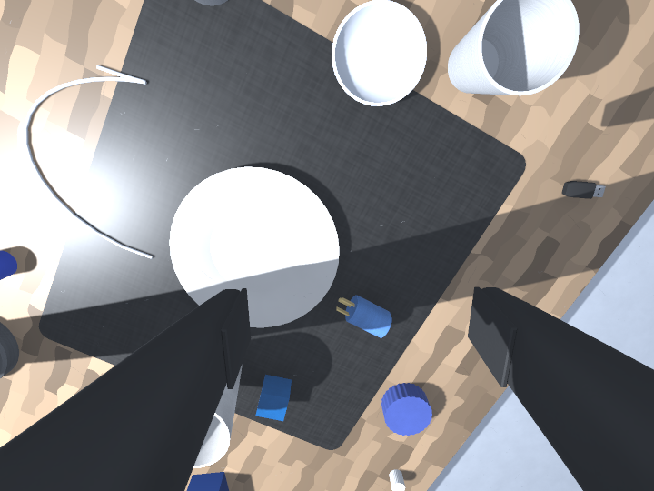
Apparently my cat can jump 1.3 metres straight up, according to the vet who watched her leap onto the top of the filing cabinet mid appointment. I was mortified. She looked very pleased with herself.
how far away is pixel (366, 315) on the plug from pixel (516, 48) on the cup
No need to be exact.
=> I get 0.29 metres.
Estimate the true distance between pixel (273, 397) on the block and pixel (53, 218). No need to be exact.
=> They're about 0.31 metres apart.
